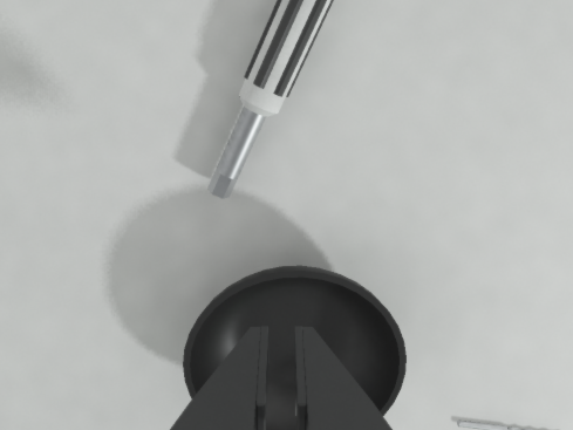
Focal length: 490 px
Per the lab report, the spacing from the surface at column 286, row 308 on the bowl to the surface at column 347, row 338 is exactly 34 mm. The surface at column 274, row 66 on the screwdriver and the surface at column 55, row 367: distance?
188 mm
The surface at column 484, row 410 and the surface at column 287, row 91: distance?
201 mm
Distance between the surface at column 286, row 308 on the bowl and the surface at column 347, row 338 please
34 mm
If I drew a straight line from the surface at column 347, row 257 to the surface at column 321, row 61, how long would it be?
90 mm
